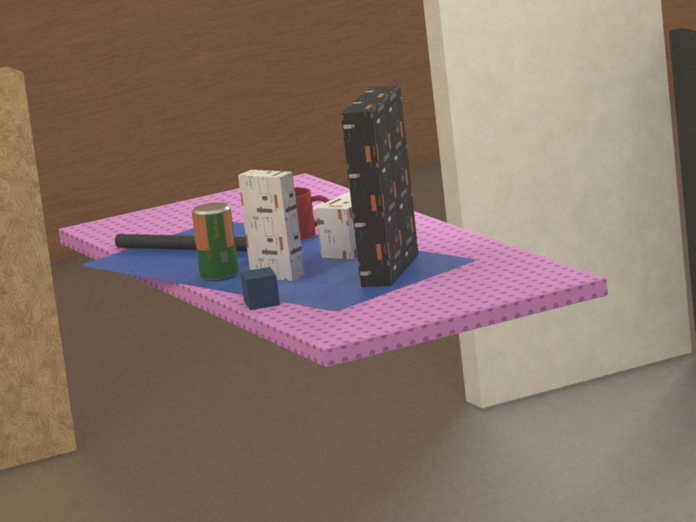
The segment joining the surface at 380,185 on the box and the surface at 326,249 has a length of 0.29 m.
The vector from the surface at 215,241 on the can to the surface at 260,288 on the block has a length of 0.21 m.
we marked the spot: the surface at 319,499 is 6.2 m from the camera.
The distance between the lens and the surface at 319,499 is 6.2 m.
